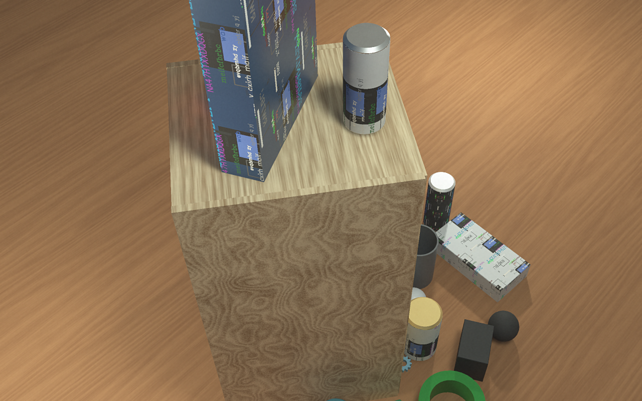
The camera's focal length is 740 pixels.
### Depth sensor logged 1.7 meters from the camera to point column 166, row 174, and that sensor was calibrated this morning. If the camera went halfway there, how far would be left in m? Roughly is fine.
0.85 meters.

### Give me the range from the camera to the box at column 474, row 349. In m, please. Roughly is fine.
1.32 meters.

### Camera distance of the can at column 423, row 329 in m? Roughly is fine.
1.29 meters.

